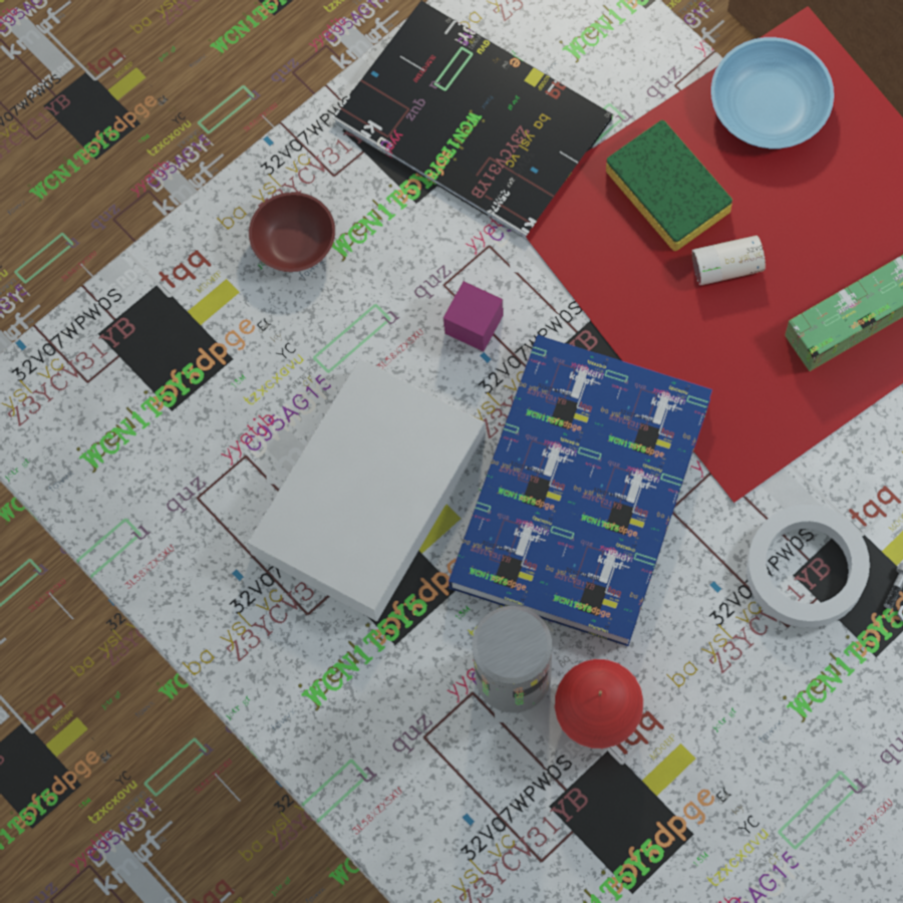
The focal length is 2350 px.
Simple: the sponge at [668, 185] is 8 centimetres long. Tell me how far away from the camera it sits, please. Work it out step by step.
Real size = 8.0 cm (from the question)
Edges: (631, 141), (705, 228)
Size in the image = sqrt((705 - 631)^2 + (228 - 141)^2) = 114 px
Distance = focal length * real size / size in the image = 2350 * 8.0 / 114 = 164.9 cm
